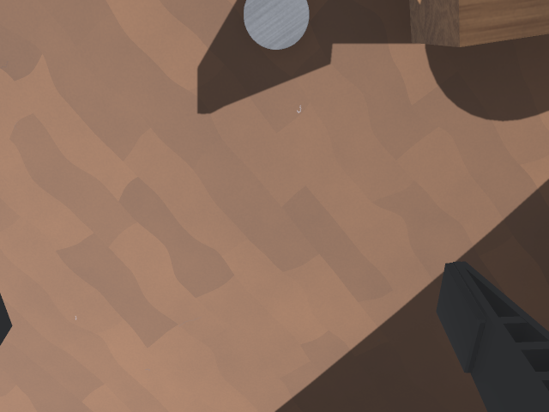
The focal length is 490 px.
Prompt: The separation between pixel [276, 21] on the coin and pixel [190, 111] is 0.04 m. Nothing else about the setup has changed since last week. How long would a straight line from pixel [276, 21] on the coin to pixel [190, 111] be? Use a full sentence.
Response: The Euclidean distance from pixel [276, 21] on the coin to pixel [190, 111] measures 0.04 m.

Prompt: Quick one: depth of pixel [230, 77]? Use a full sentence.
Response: The distance from the camera to pixel [230, 77] is 0.16 m.

